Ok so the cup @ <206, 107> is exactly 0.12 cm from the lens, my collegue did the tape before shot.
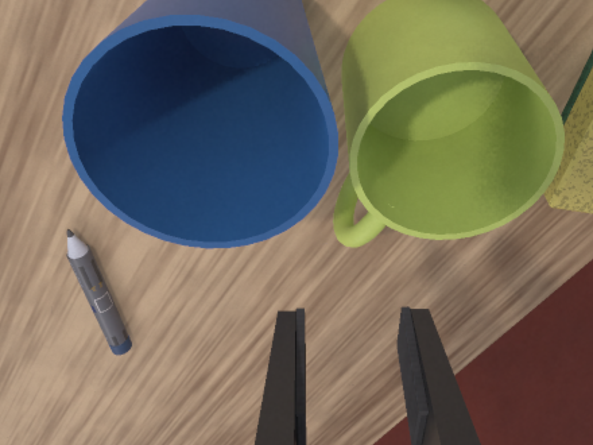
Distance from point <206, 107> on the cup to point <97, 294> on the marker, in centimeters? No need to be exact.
My estimate is 17 cm.
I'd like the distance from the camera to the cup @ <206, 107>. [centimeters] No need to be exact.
Roughly 27 cm. The 0.12 cm figure must have the wrong number or unit.
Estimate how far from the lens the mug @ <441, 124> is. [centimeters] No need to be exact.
31 cm from the camera.
